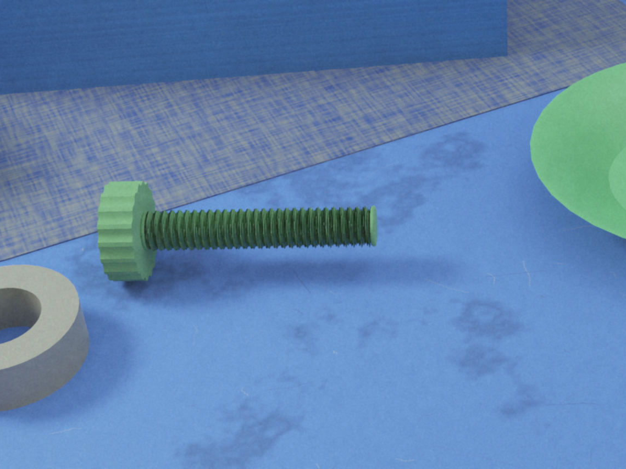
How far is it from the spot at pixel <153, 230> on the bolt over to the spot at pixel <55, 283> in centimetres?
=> ~4.2cm.
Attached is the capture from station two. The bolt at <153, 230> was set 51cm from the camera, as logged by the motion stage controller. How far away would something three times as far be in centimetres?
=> 153cm.
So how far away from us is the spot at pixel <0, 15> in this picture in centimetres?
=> ~62.2cm.
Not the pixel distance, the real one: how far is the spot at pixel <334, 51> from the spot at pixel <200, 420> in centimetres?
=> ~23.1cm.
